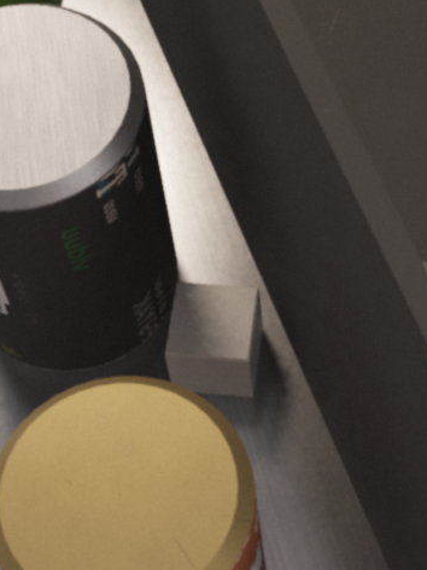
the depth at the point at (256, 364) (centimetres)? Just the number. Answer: 50.6
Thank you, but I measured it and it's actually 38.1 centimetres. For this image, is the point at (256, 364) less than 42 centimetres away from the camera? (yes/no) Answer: yes
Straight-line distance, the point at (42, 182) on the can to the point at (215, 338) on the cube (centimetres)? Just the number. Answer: 7
